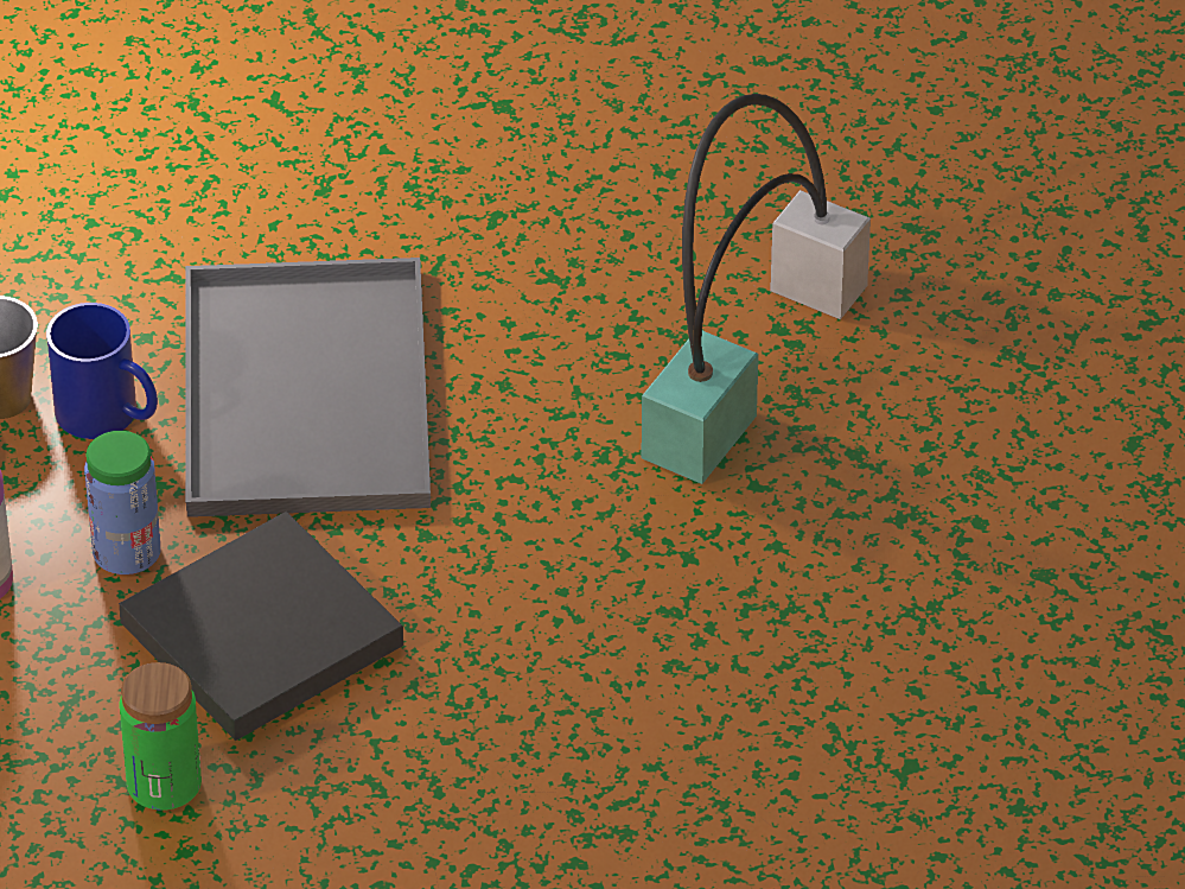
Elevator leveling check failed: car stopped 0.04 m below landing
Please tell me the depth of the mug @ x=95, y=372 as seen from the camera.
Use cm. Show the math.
Physical size ≈ 7.6 cm
Edges: (52, 381), (131, 357)
Size in the image = √((131 − 52)² + (381 − 357)²) = 83 px
Focal length ≈ 5590 px
Distance from the camera = focal length × physical size ÷ size in the image = 5590 × 7.6 ÷ 83 = 511.9 cm
